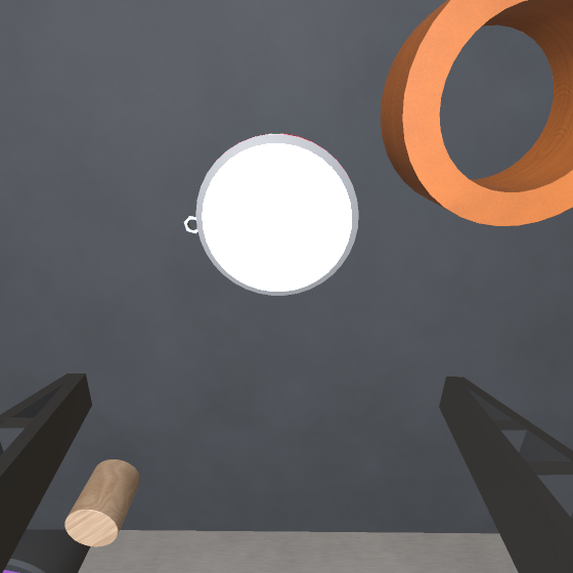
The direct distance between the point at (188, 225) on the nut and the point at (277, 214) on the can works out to 2.6 inches.
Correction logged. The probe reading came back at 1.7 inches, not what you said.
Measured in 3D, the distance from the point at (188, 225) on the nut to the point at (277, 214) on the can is 1.7 inches.
